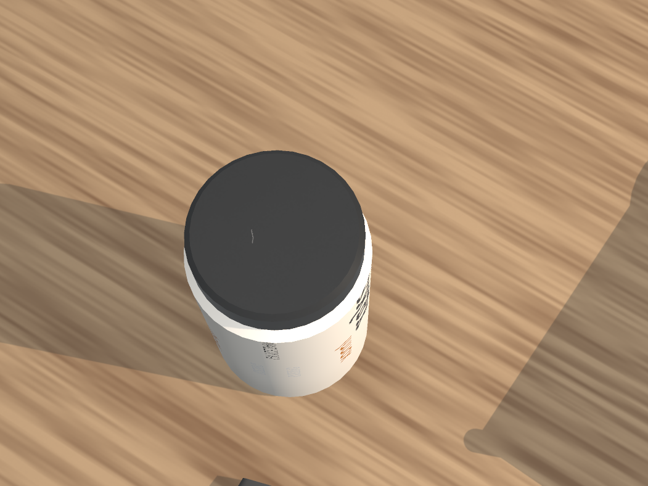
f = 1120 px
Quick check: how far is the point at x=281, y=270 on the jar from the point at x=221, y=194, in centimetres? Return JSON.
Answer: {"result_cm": 3.3}
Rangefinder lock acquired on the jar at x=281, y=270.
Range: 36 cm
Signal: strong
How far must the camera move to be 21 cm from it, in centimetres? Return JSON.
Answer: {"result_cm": 15}
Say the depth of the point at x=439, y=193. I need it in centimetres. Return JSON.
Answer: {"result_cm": 49.6}
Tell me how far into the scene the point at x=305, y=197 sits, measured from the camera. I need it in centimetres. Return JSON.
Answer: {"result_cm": 36.8}
